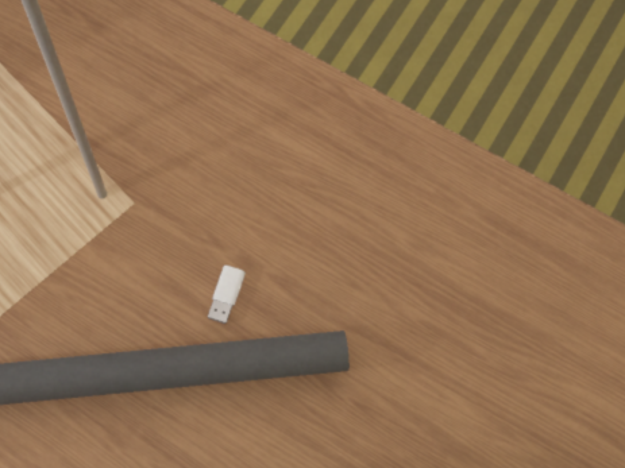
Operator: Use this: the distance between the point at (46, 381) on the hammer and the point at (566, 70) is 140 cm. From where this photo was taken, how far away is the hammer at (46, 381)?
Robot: 61.6 cm
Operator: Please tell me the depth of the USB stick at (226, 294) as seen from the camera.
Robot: 66 cm
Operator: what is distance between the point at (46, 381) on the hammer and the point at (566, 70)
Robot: 140 cm
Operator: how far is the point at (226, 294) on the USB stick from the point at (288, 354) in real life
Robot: 6.1 cm
